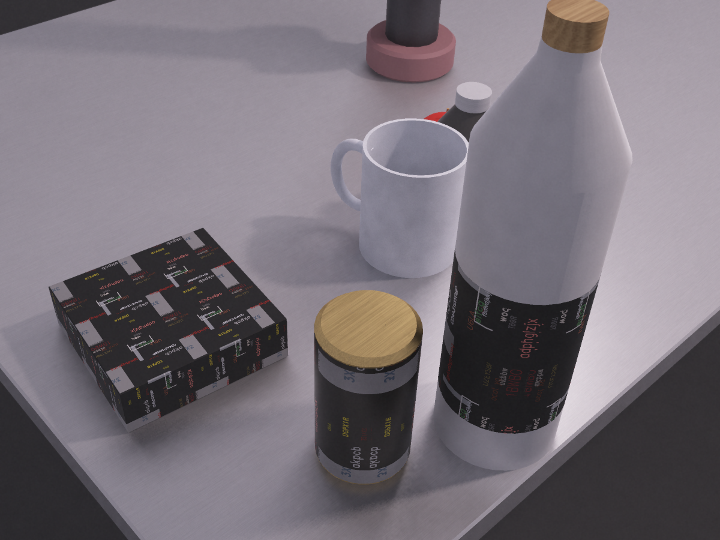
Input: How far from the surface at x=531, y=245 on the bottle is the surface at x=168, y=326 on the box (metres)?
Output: About 0.289 m apart.
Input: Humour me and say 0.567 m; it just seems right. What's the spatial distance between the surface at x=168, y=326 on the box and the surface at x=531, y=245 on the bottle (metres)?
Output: Looks like 0.289 m.
